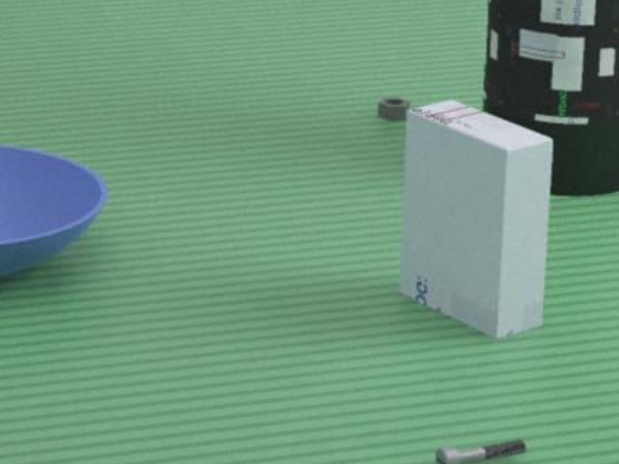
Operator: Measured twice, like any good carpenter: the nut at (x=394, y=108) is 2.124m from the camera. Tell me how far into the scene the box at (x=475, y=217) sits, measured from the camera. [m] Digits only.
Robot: 1.714
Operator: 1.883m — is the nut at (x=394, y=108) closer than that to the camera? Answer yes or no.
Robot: no
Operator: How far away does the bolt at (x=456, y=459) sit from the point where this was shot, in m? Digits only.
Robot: 1.531
